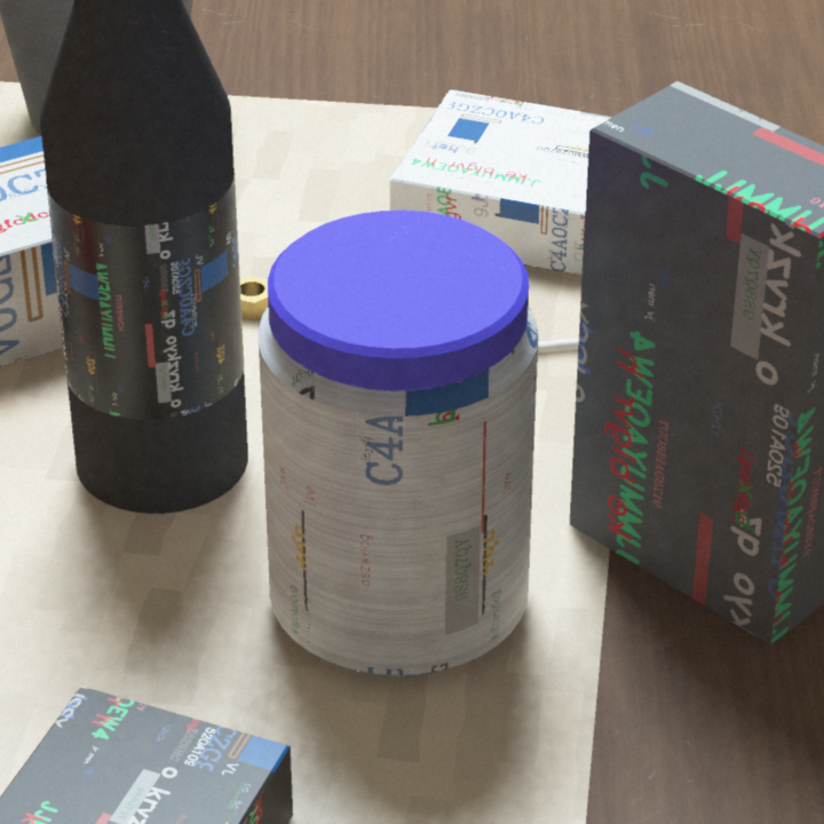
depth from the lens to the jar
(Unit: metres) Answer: Around 0.696 m.
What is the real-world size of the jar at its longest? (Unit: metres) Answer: Around 0.142 m.
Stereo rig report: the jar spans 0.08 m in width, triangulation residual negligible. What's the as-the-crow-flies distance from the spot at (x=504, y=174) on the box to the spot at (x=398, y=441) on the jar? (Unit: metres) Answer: Around 0.269 m.
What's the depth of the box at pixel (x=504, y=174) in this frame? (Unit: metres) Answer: Around 0.937 m.
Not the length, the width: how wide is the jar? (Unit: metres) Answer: 0.08 m.
